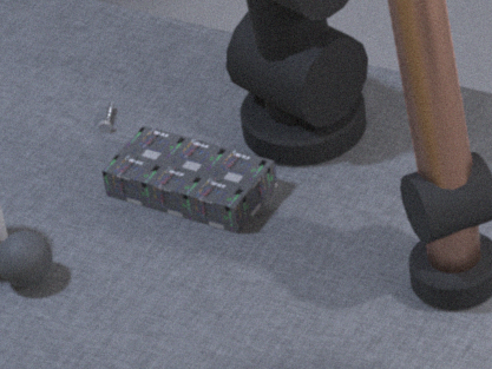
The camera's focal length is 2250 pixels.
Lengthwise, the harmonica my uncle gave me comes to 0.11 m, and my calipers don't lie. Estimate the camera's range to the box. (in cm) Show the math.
Physical size ≈ 17.2 cm
Edge pixels: (114, 158), (265, 199)
Apparent size = sqrt((265 - 114)^2 + (199 - 158)^2) = 156 px
Distance = focal length * physical size / apparent size = 2250 * 17.2 / 156 = 248.1 cm
